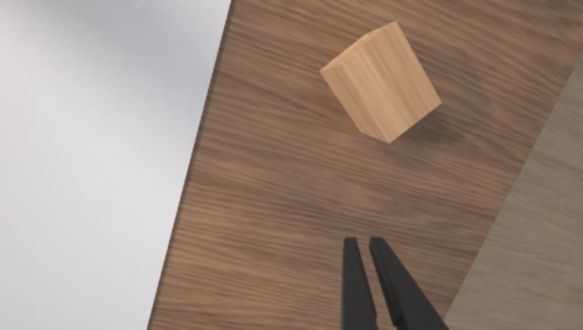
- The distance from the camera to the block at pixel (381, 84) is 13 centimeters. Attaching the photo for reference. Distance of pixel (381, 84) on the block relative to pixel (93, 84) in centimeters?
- 13.8 cm.
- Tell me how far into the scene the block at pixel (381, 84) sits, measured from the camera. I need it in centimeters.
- 13 cm.
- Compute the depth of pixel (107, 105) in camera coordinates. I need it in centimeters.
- 14.6 cm.
